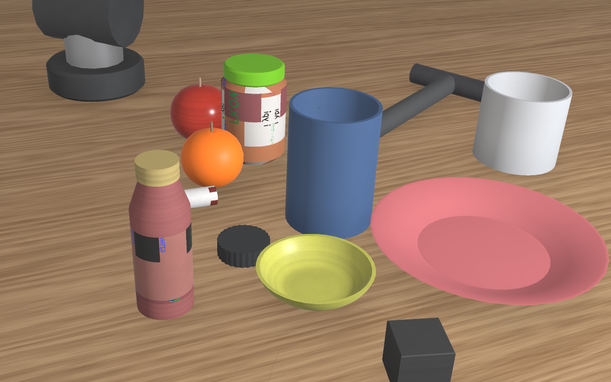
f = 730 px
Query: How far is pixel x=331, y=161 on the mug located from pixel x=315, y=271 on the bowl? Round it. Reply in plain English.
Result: 9 cm or so.
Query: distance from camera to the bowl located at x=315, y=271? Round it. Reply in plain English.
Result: The depth is 59 cm.
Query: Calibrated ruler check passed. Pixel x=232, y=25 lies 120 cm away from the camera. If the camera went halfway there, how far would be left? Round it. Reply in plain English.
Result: Going by the figure you gave, it's 60 cm.
